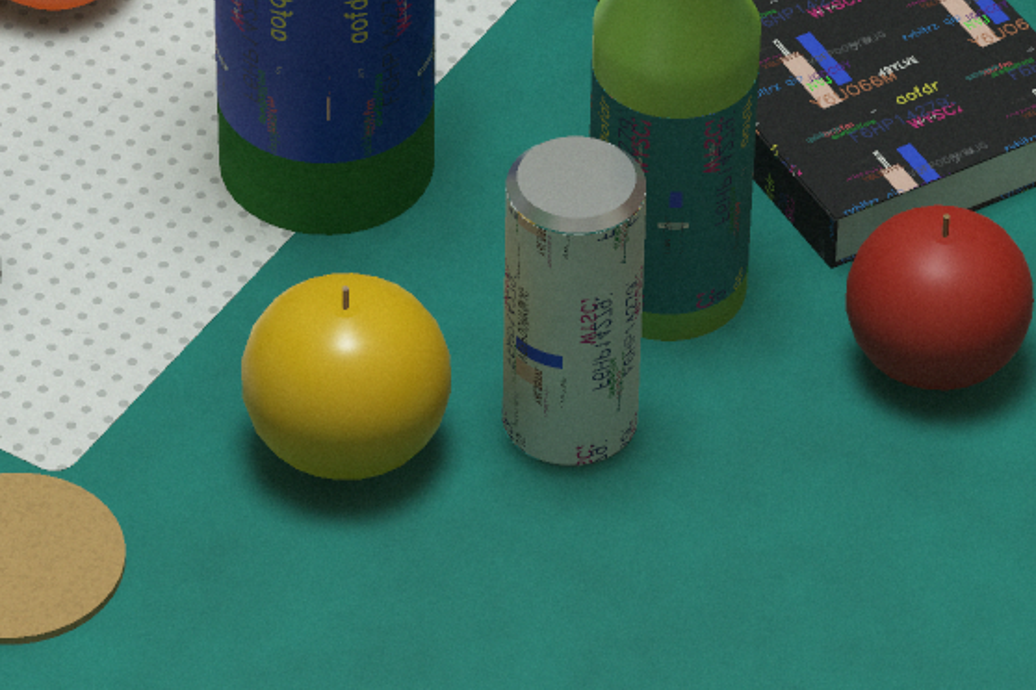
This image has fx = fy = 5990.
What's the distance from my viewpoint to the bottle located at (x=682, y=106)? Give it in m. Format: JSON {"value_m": 2.3}
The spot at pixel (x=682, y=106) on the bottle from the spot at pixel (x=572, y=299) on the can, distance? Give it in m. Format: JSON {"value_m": 0.09}
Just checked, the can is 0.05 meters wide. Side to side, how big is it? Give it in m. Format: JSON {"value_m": 0.05}
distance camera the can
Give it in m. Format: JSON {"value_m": 2.19}
